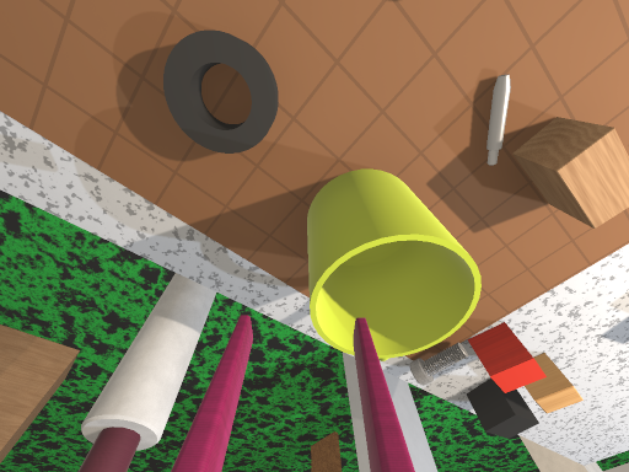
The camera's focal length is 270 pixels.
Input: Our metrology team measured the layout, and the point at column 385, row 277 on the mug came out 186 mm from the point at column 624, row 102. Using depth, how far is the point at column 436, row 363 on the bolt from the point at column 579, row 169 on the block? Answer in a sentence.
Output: A straight line from the point at column 436, row 363 on the bolt to the point at column 579, row 169 on the block would be 215 mm long.
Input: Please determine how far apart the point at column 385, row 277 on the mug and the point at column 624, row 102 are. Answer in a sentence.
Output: From the point at column 385, row 277 on the mug to the point at column 624, row 102 it is 186 mm.
